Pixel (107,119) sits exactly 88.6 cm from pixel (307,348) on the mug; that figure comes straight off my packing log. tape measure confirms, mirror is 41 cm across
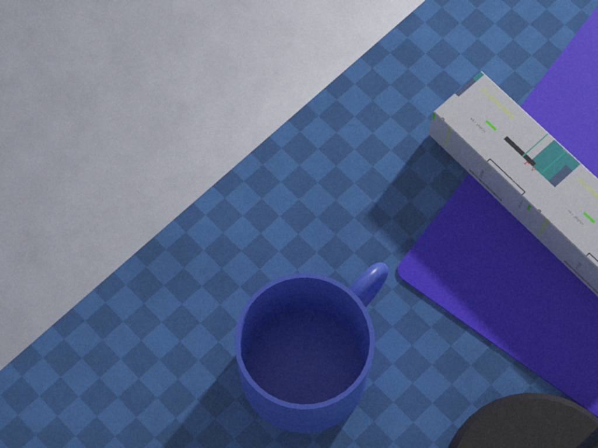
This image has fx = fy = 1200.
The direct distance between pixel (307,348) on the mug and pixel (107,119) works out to 88.6 cm.
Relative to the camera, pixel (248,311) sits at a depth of 60 cm.
